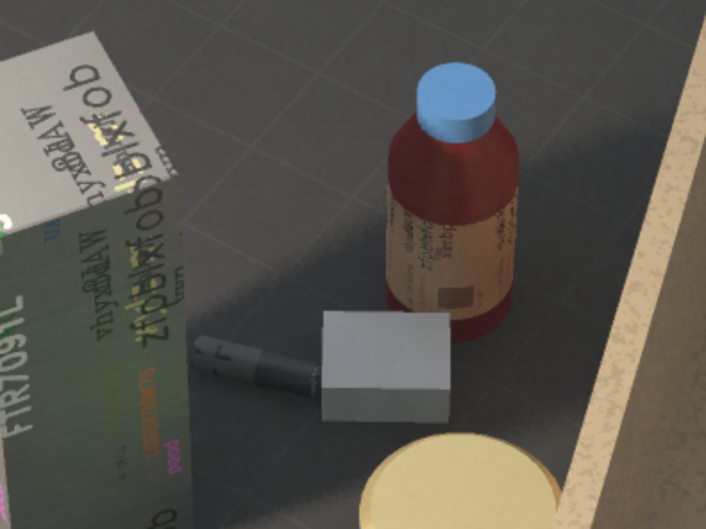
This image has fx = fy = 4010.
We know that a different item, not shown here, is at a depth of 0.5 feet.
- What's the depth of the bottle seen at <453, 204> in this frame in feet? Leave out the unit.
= 5.1
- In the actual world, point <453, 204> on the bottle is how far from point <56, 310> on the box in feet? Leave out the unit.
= 0.7
